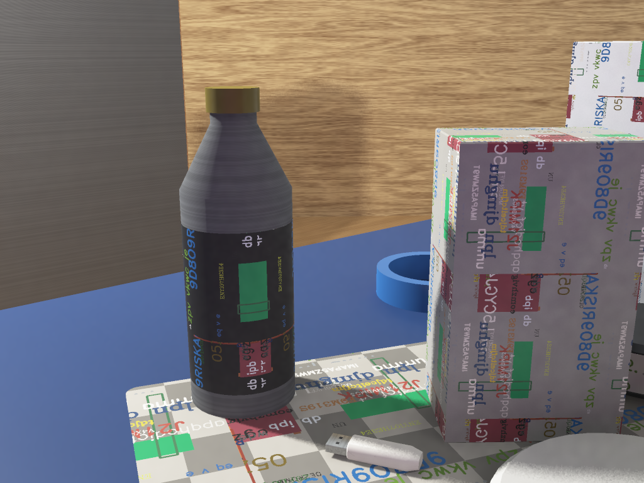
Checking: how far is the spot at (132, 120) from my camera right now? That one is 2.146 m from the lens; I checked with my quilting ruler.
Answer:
2.146 m
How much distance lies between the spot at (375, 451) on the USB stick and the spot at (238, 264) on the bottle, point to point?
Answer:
0.163 m
